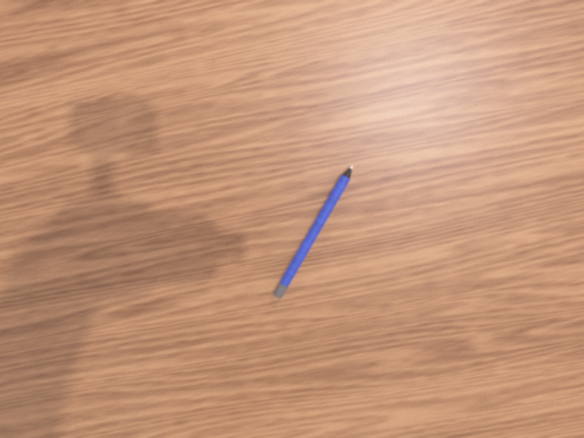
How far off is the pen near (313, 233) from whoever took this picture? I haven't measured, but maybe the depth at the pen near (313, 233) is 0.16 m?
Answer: Around 0.428 m.
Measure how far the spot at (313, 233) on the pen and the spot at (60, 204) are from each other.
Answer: The distance is about 0.207 m.
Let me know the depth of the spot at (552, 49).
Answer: 0.409 m from the camera.
